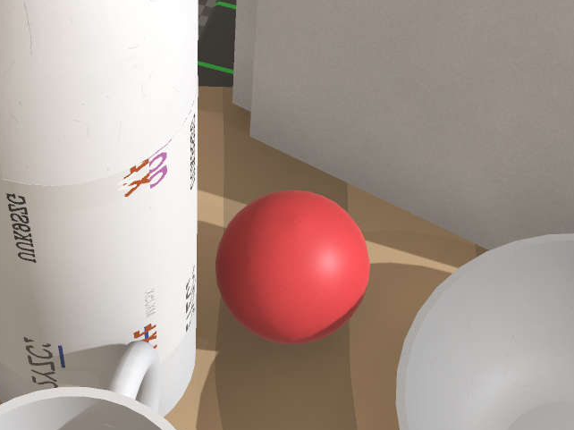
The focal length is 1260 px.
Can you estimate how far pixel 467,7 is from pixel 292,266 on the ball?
10.6 centimetres.
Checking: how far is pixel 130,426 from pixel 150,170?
7.5 centimetres.
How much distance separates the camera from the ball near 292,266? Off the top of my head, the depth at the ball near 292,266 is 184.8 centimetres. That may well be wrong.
43.5 centimetres.
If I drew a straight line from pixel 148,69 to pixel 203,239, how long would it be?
20 centimetres.
